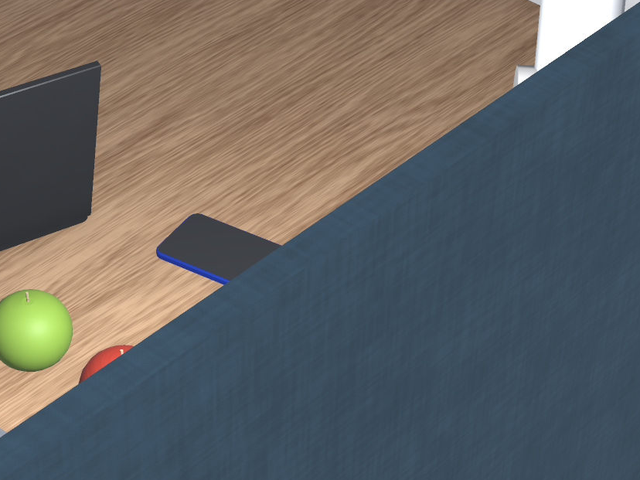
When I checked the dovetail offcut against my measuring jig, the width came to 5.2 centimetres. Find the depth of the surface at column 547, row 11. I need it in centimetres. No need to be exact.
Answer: 167 centimetres
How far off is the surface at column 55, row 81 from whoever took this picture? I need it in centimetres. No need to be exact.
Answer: 171 centimetres
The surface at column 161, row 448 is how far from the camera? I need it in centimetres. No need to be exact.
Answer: 89 centimetres
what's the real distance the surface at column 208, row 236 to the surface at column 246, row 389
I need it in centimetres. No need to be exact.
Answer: 95 centimetres
